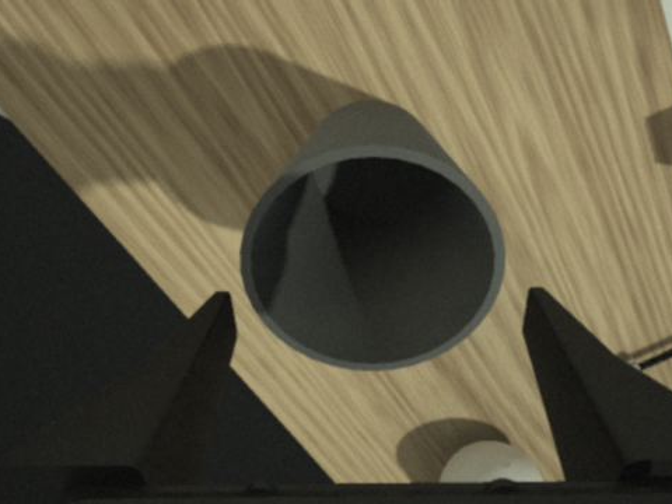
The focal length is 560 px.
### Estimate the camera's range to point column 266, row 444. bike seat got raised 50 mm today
In camera coordinates, point column 266, row 444 has a depth of 1439 mm.

